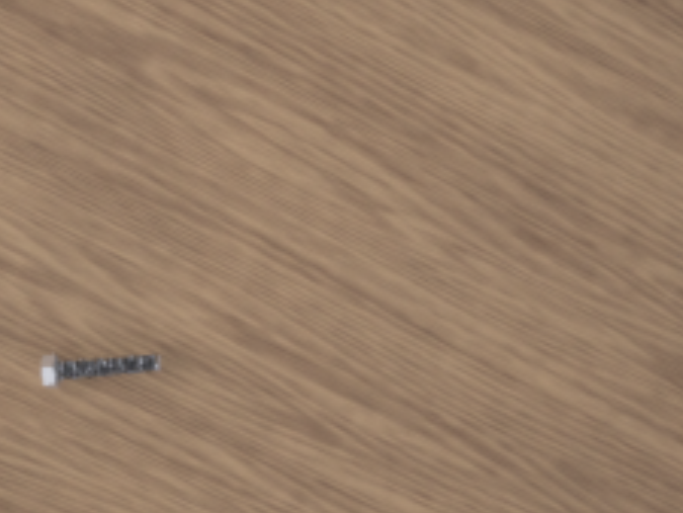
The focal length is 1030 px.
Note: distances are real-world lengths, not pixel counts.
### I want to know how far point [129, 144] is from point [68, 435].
roughly 12.5 cm

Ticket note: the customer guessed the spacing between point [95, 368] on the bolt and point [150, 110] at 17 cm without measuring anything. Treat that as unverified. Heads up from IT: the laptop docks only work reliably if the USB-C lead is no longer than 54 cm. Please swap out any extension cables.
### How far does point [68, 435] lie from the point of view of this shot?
roughly 42.4 cm

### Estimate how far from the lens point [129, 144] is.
roughly 40.5 cm

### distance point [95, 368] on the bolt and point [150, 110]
roughly 10.6 cm

